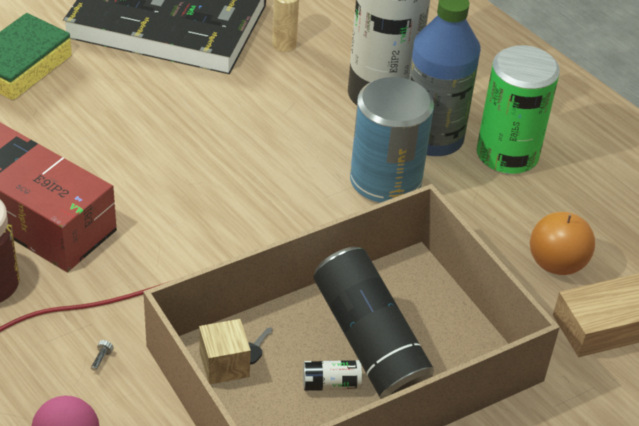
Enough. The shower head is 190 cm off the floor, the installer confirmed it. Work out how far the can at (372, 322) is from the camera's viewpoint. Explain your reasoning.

True size: about 5.2 cm
Edges: (346, 335), (397, 306)
Size in pixels = sqrt((397 - 346)^2 + (335 - 306)^2) = 59 px
Focal length: about 1350 px
Depth = focal length * true size / size in pixels = 1350 * 5.2 / 59 = 119.0 cm
